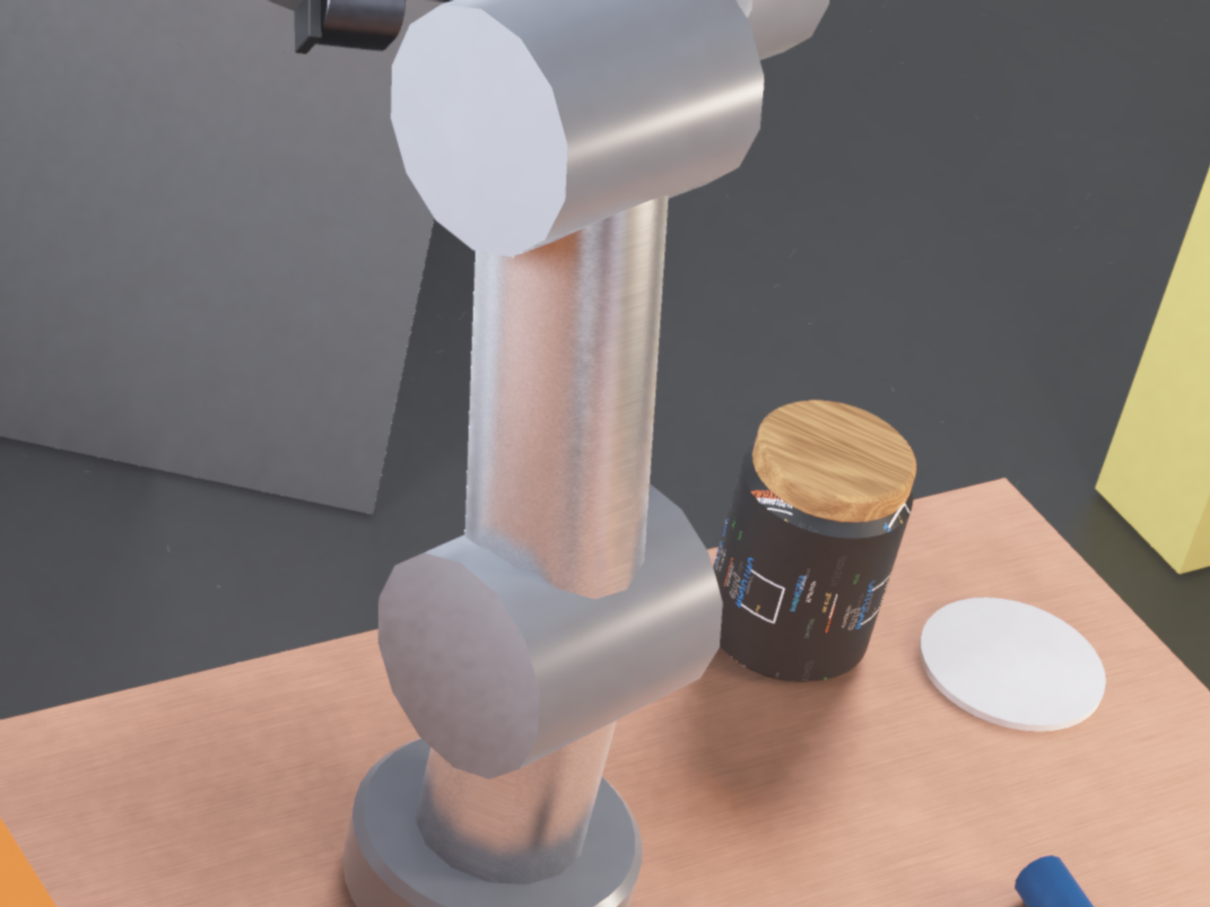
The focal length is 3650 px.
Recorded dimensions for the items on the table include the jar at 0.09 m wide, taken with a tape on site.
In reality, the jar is 0.09 m wide.
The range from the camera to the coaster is 1.98 m.
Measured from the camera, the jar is 1.87 m away.
